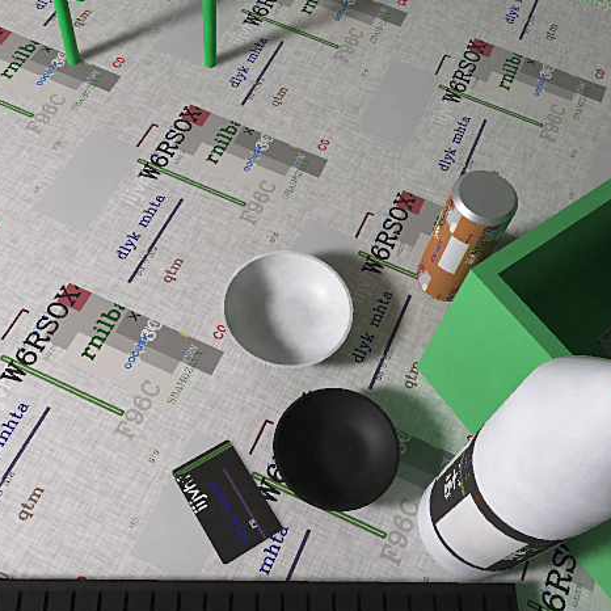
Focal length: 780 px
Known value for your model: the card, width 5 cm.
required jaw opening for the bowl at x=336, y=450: 10 cm
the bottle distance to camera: 38 cm
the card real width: 5 cm
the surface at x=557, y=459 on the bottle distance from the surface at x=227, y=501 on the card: 29 cm
